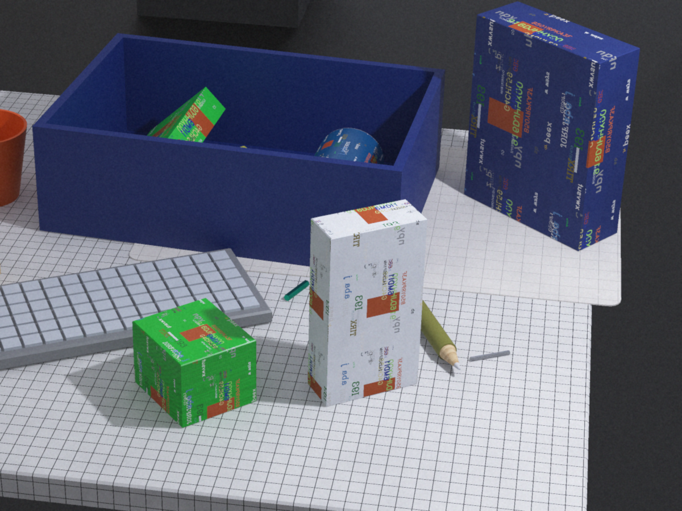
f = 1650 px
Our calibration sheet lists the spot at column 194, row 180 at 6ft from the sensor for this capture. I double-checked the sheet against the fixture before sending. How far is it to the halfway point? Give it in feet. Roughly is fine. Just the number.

3

